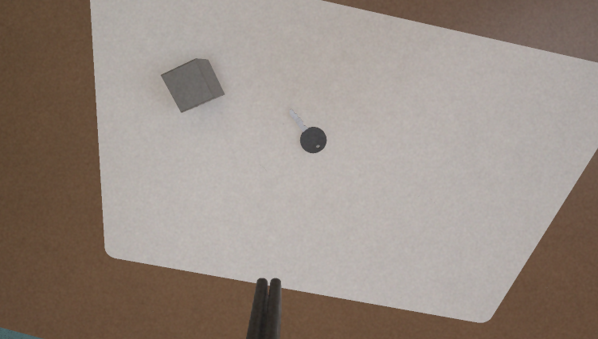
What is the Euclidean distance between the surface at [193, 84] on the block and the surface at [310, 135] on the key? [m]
Straight line: 0.117 m.

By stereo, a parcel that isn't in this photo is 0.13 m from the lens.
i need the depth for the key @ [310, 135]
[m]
The key @ [310, 135] sits about 0.27 m away.

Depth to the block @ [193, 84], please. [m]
Approximately 0.223 m.

